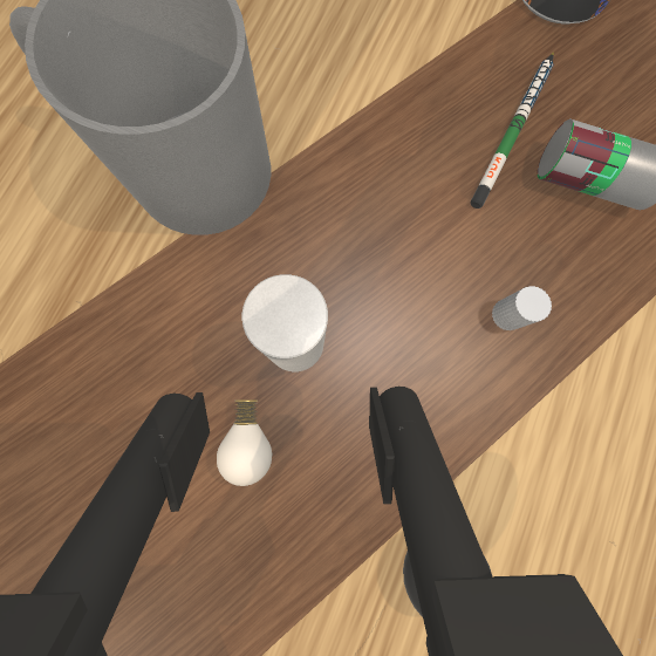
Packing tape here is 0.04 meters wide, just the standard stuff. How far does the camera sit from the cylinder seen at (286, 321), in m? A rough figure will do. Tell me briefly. Along the camera's viewing axis, the cylinder seen at (286, 321) is 0.14 meters out.
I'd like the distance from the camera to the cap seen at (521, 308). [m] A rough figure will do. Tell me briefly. The camera is separated from the cap seen at (521, 308) by 0.2 meters.
